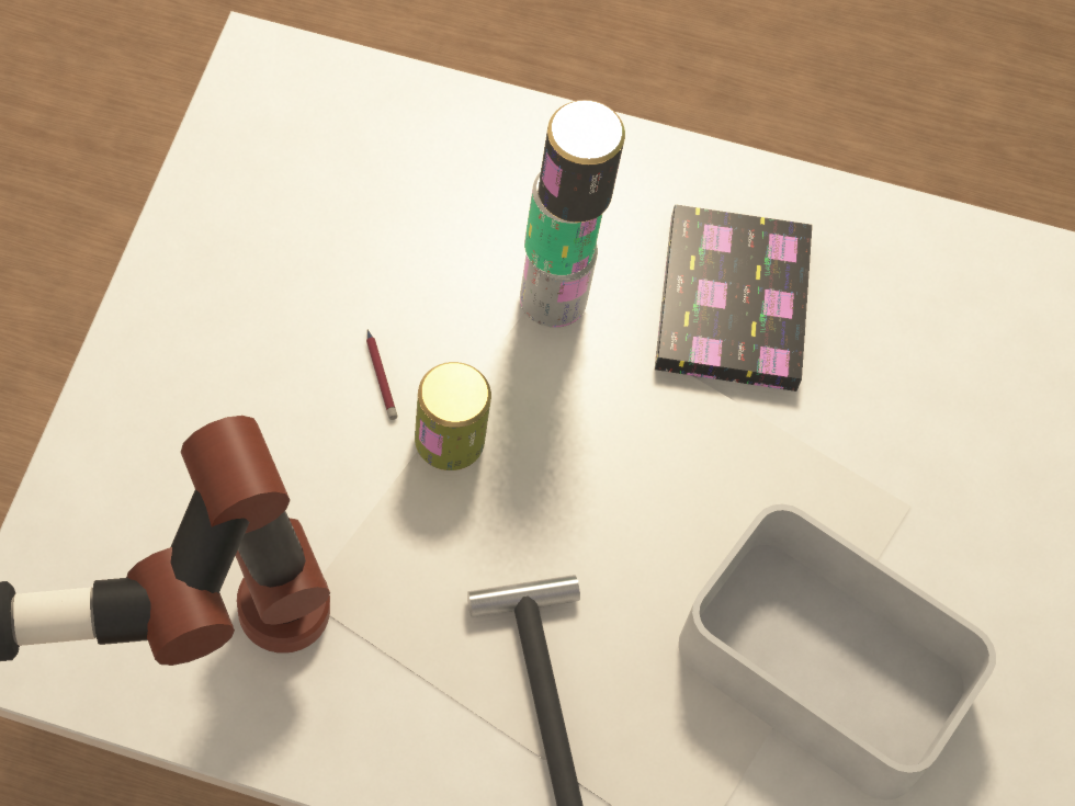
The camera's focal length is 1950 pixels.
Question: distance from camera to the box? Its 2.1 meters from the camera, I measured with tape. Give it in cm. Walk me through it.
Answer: Distance ≈ 210.0 cm, as given
So the depth is 210.0 cm.
